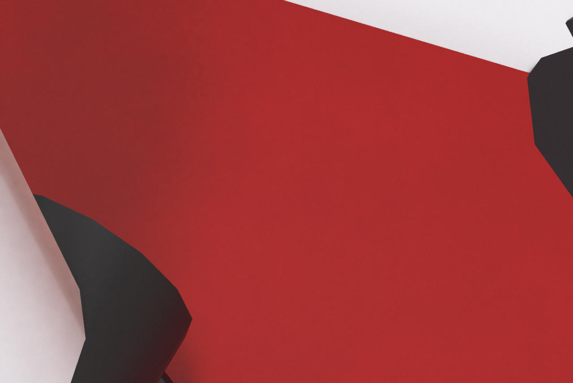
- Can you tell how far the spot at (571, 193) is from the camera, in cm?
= 34
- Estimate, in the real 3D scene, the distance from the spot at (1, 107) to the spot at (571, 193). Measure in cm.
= 52.9
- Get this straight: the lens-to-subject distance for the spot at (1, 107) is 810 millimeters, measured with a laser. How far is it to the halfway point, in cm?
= 40.5
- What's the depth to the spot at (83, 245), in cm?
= 56.2
